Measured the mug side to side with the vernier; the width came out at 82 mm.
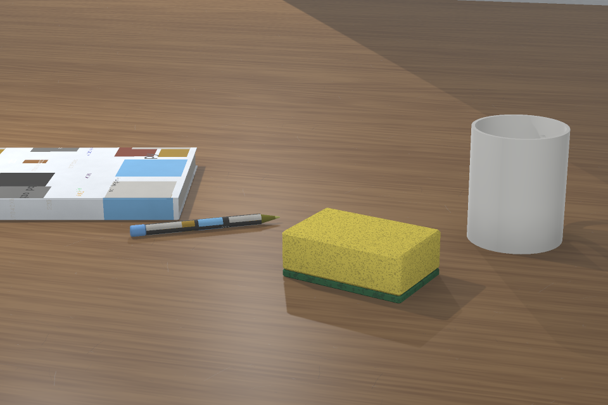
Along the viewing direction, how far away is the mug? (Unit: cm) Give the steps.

Physical size = 8.2 cm (as stated)
Opposite edges: (469, 182), (565, 186)
Size in the image = √((565 - 469)² + (186 - 182)²) = 96 px
Focal length ≈ 1140 px
Depth = focal length · physical size / size in the image = 1140 · 8.2 / 96 = 97.4 cm
